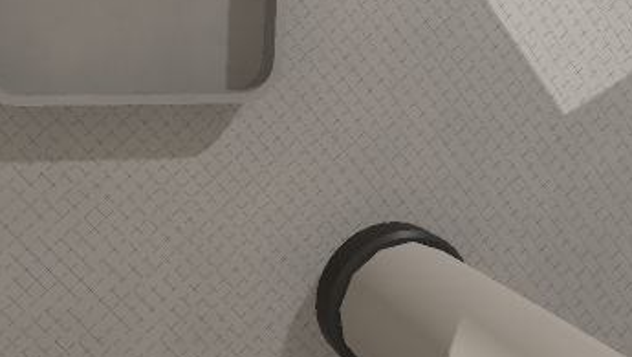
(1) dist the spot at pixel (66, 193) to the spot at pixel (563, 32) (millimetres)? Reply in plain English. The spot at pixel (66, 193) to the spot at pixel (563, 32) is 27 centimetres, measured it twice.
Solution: A string stretched from the spot at pixel (66, 193) to the spot at pixel (563, 32) would measure 270 millimetres.
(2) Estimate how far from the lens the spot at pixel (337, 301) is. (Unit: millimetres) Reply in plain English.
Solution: The depth at the spot at pixel (337, 301) is 393 millimetres.
